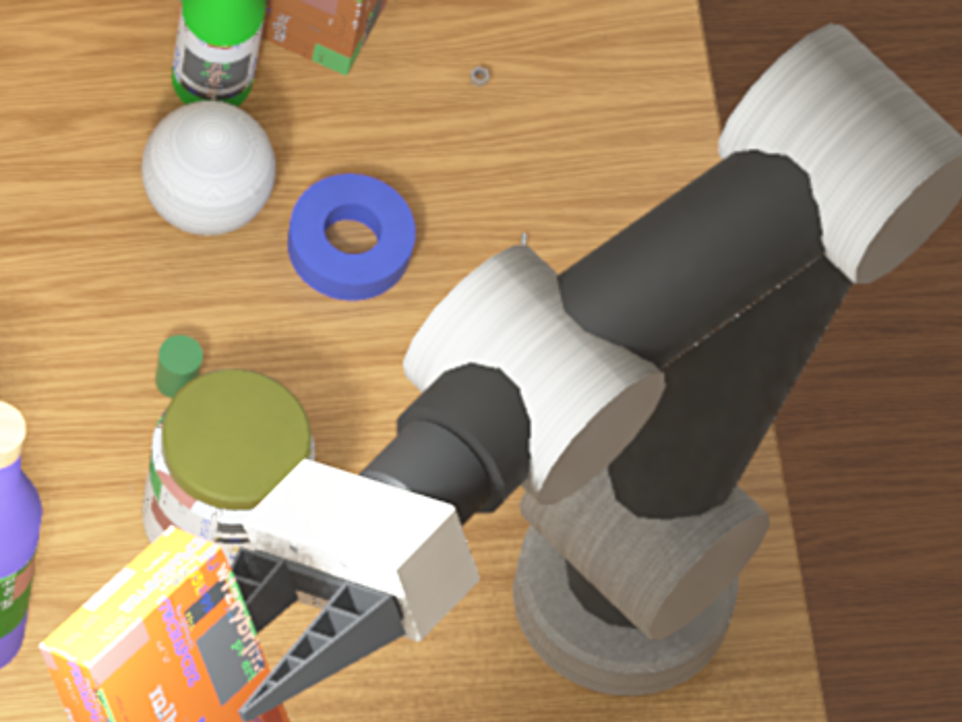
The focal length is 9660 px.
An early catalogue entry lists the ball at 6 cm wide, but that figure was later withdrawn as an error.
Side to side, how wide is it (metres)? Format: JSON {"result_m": 0.07}
